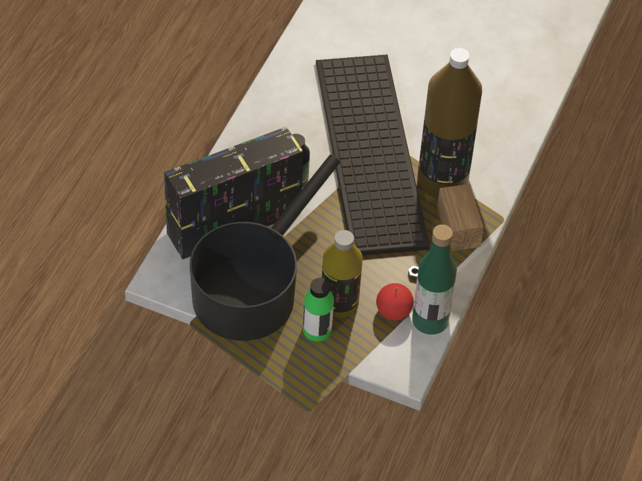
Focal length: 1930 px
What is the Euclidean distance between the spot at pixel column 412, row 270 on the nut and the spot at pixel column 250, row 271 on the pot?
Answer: 0.27 m
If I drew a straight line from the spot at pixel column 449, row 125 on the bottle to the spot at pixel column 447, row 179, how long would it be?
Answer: 0.14 m
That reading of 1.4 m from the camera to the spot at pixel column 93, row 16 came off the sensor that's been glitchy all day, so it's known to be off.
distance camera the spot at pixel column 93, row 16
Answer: 4.54 m
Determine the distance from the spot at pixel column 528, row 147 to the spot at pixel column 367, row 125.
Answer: 0.28 m
